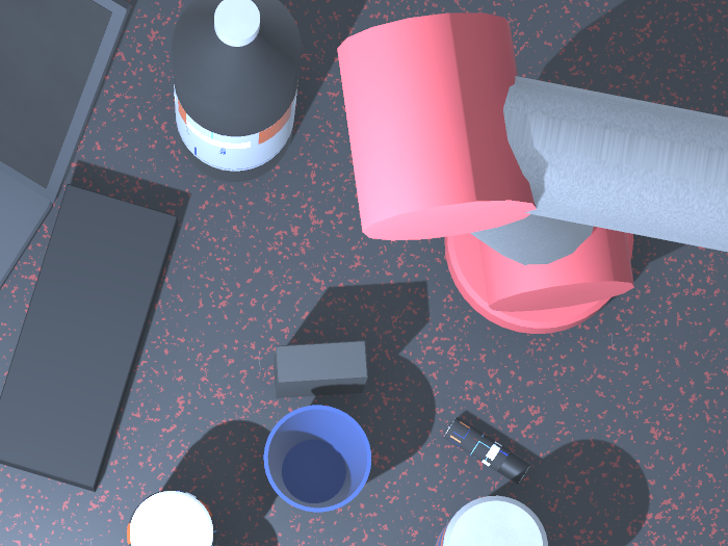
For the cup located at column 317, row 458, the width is 0.08m.
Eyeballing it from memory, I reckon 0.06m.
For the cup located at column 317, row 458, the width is 0.08m.
